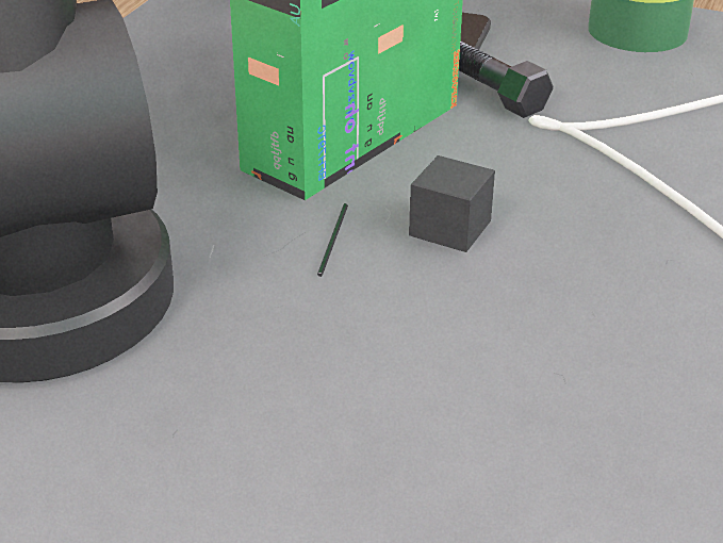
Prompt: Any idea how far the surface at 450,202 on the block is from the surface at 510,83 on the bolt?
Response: 6.6 inches

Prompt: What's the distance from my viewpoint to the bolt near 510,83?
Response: 31.7 inches

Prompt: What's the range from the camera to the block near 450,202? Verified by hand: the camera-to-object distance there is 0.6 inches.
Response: Roughly 26.4 inches. The 0.6 inches figure must have the wrong number or unit.

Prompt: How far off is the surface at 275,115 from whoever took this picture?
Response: 27.9 inches

